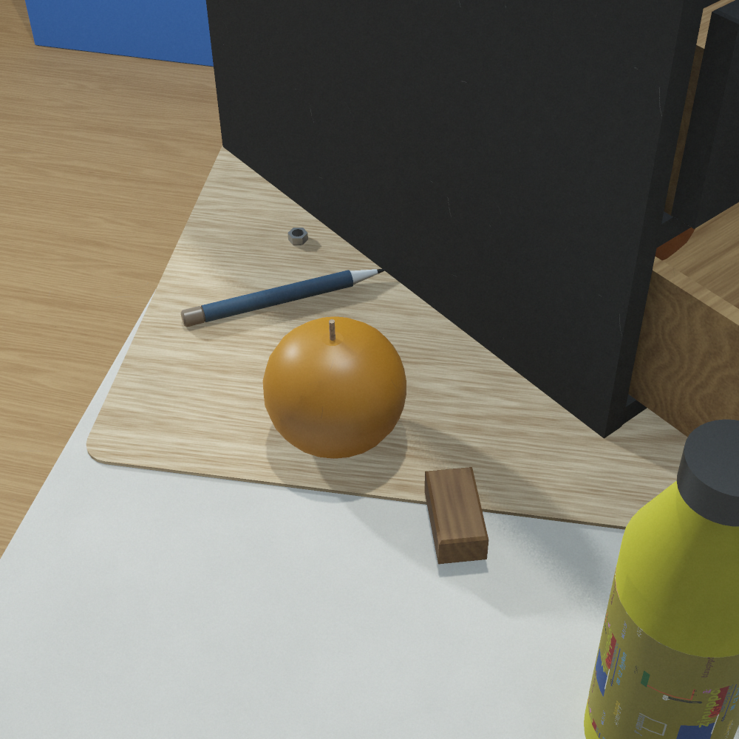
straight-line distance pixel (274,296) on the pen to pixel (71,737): 0.252 m
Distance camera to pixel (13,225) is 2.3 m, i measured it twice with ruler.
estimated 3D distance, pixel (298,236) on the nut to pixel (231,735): 0.323 m
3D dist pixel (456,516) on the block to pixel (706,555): 0.177 m
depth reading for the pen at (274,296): 0.664 m
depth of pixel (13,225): 2.3 m
